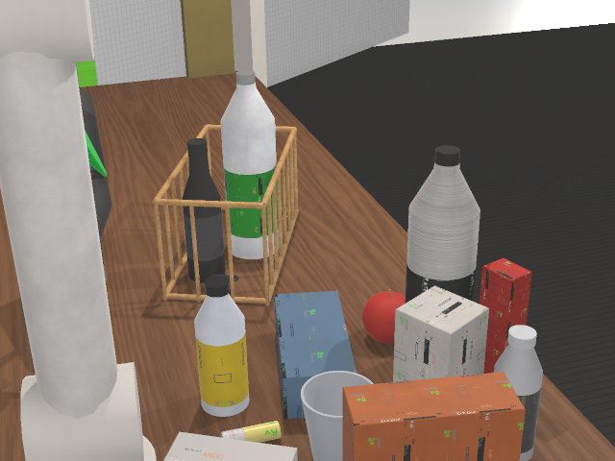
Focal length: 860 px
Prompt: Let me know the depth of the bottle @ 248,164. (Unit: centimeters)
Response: Its depth is about 138.5cm.

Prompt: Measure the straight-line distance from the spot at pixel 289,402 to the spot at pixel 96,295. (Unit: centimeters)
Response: About 32.6cm.

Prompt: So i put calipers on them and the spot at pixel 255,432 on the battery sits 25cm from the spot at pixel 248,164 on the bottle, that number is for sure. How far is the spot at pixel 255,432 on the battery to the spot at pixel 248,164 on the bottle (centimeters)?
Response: I get 25cm.

